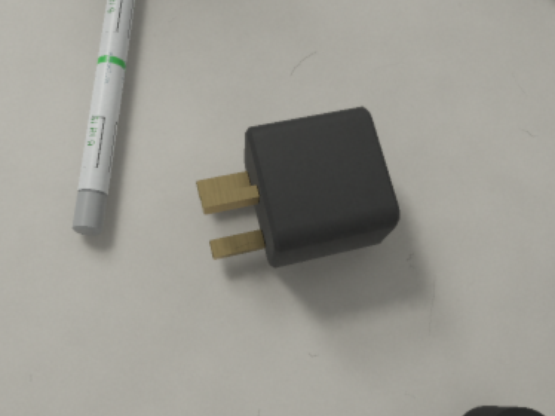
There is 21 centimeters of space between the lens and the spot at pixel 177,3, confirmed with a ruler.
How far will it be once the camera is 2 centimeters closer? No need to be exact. 19 centimeters.
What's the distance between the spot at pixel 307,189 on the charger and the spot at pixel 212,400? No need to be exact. 7 centimeters.
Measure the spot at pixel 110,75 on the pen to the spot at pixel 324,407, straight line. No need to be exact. 12 centimeters.
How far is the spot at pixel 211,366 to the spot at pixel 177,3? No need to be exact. 12 centimeters.
